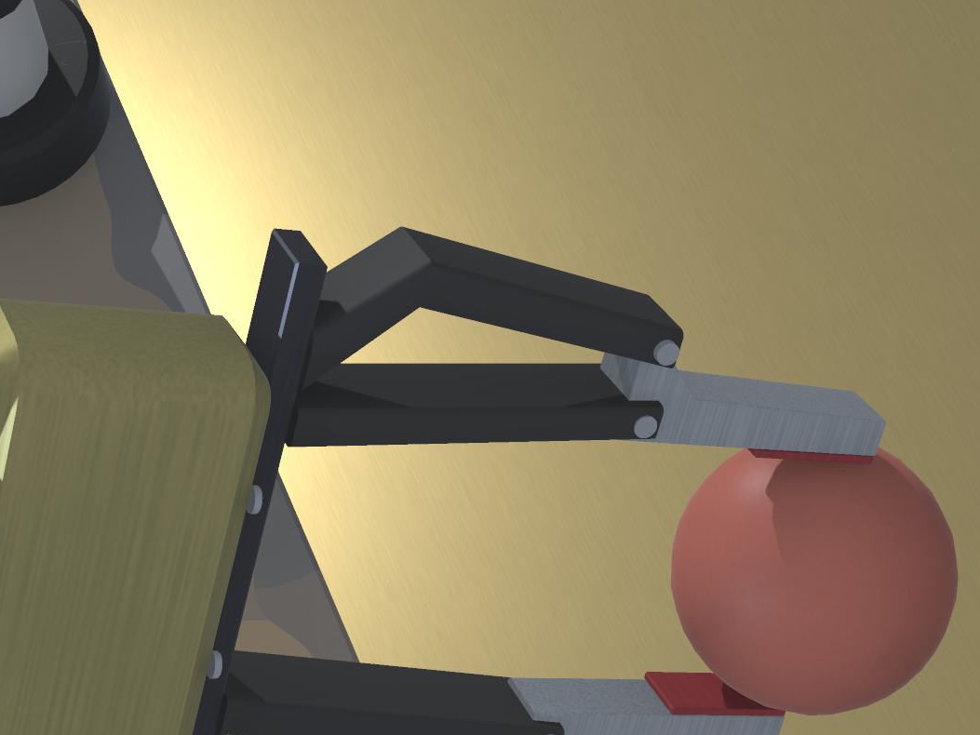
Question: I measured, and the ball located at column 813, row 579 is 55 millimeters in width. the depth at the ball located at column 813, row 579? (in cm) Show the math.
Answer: Actual size ≈ 5.5 cm (as stated)
Edges: (671, 582), (957, 580)
Apparent size = sqrt((957 - 671)^2 + (582 - 580)^2) = 286 px
Focal length ≈ 2560 px
Depth = focal length * actual size / apparent size = 2560 * 5.5 / 286 = 49.2 cm
